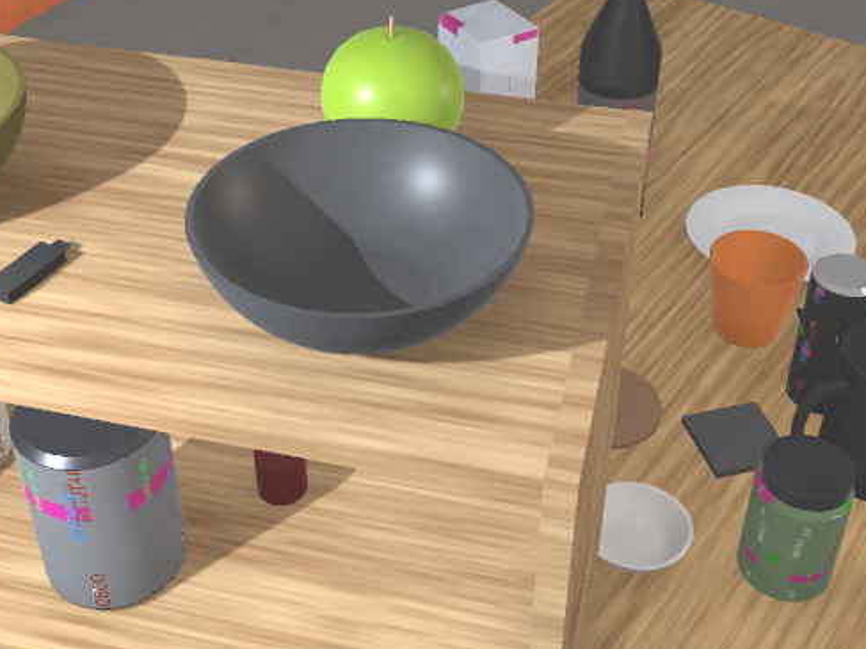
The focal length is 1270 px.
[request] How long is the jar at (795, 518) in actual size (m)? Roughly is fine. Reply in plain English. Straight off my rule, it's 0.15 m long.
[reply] Using the given value, 0.15 m.
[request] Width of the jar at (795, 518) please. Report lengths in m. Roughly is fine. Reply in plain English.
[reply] 0.08 m
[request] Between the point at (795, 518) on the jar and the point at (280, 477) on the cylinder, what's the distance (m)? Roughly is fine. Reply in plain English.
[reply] It comes to 0.47 m.
